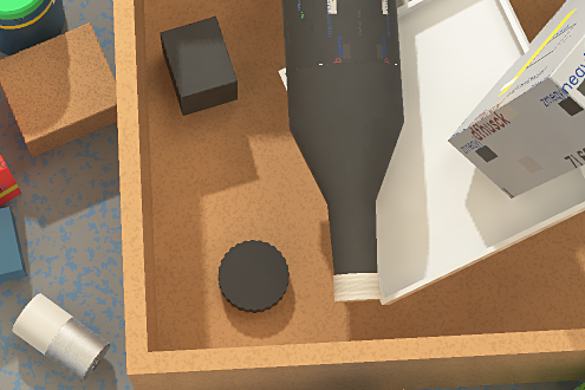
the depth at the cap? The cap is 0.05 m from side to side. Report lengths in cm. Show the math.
Real size = 5.0 cm (as stated)
Opposite edges: (218, 276), (288, 276)
Apparent size = 288 - 218 = 70 px
Focal length ≈ 1890 px
Distance = focal length × real size / apparent size = 1890 × 5.0 / 70 = 135.0 cm
